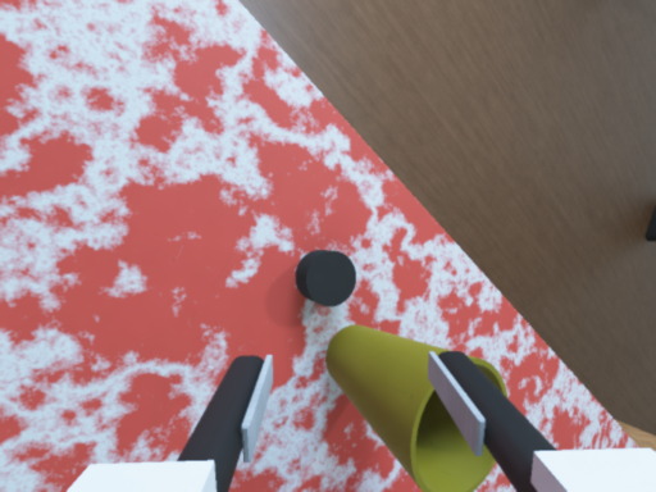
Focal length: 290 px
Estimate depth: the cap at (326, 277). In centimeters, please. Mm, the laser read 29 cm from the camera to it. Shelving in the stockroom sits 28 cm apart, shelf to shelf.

No need to estimate: it's 29 cm.

